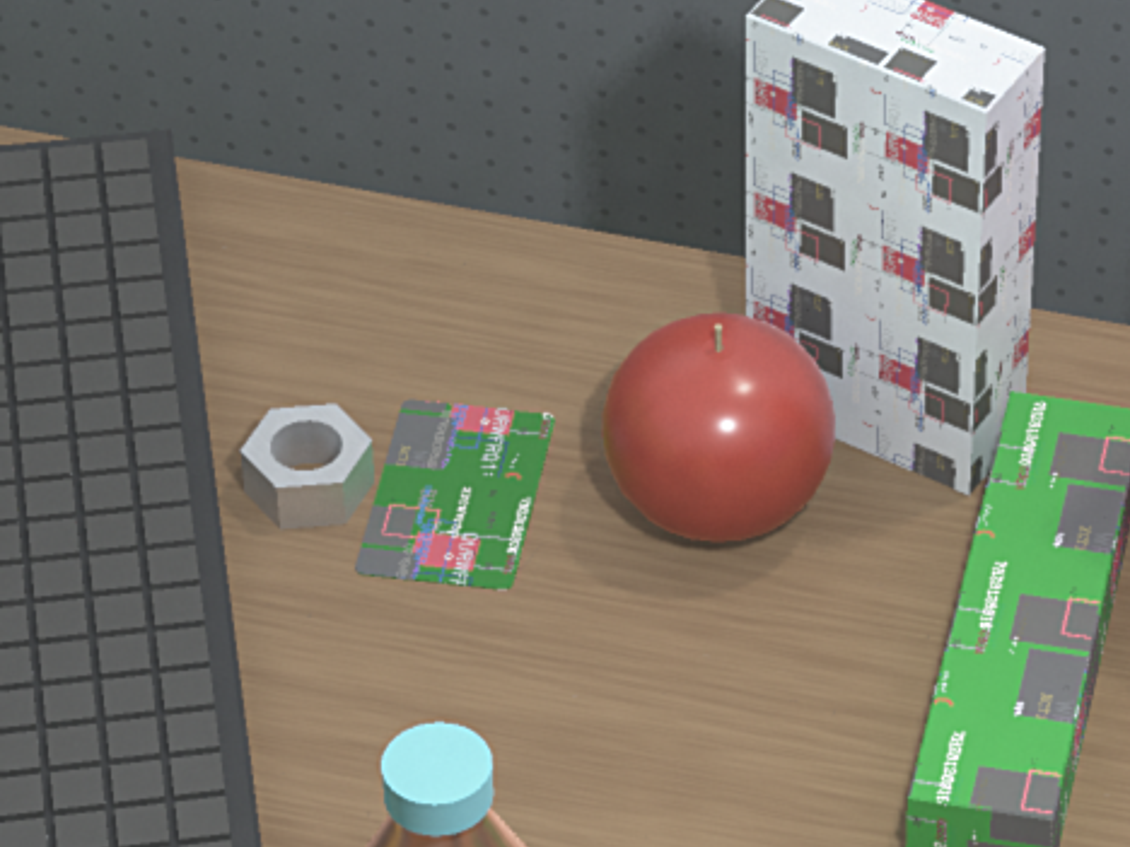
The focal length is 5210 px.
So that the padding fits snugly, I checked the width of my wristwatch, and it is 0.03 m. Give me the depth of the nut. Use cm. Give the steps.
Physical size ~ 4.4 cm
Edge pixels: (242, 472), (372, 461)
Size in the image = sqrt((372 - 242)**2 + (472 - 461)**2) = 130 px
Distance = focal length * physical size / size in the image = 5210 * 4.4 / 130 = 176.3 cm
